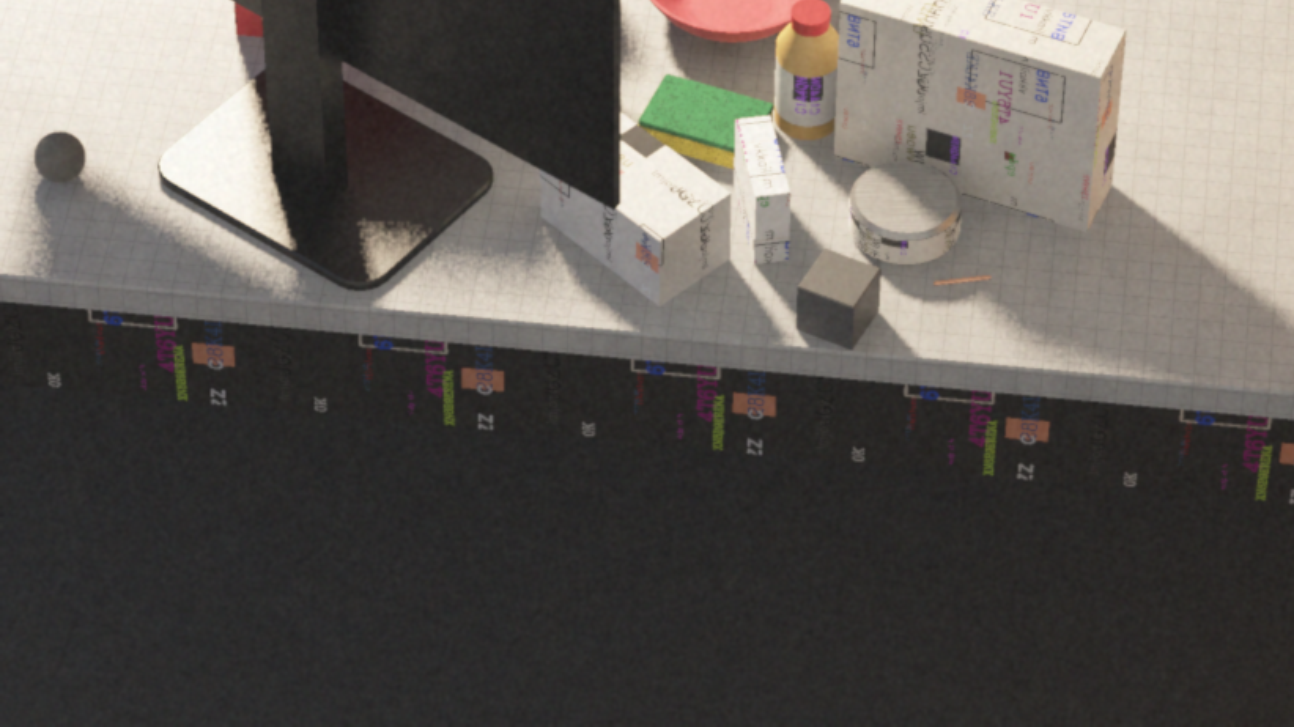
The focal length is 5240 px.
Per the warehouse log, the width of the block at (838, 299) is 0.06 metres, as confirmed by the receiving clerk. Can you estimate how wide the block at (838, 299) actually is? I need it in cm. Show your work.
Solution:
Real size ≈ 6.0 cm, as given
There's nothing to calculate: the width is 6.0 cm.
